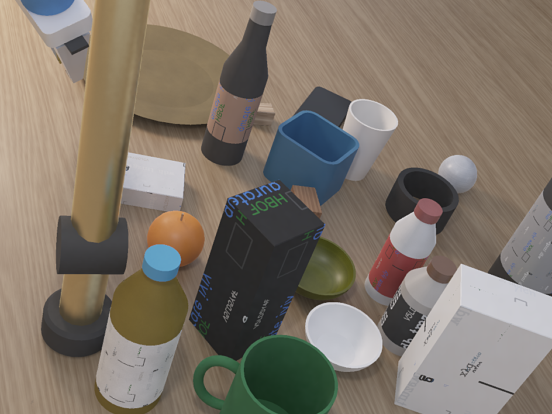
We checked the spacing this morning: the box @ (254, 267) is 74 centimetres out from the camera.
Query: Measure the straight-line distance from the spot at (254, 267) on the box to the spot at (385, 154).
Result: 55 centimetres
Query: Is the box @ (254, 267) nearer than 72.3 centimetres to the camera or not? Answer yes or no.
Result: no
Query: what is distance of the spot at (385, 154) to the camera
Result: 122.9 centimetres
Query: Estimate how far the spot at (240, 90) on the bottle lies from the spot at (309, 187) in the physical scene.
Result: 16.6 centimetres
